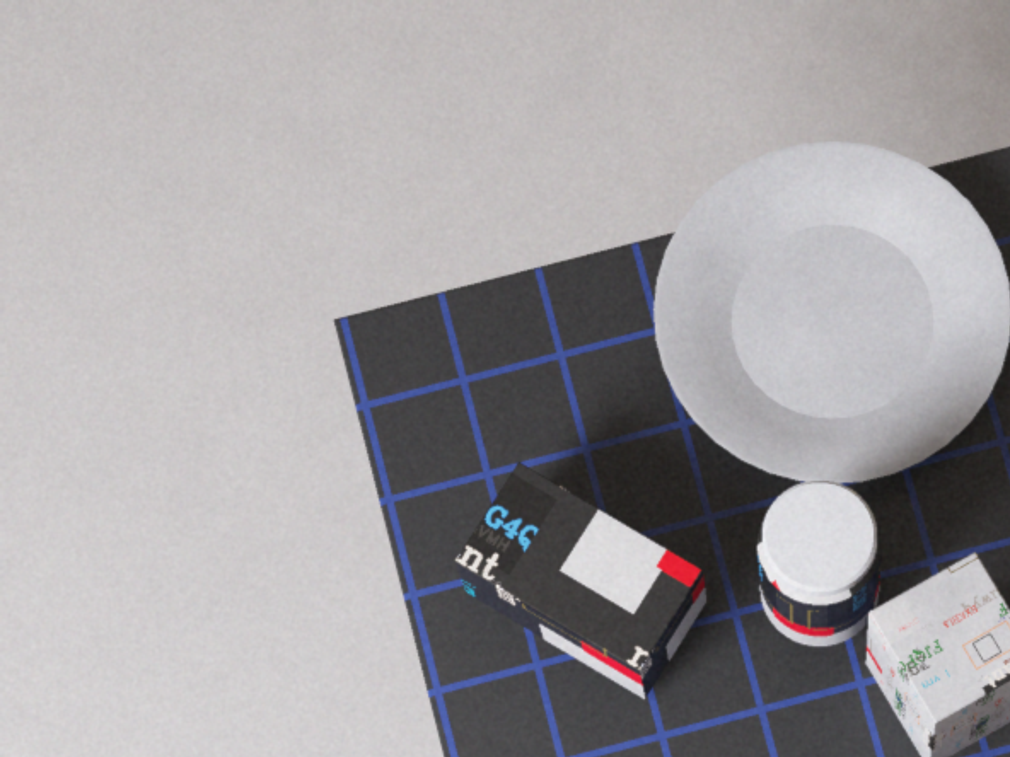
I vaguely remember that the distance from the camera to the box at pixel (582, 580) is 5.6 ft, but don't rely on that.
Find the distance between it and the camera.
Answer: Depth: 7.1 ft.
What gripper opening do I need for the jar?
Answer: Around 0.2 ft across.
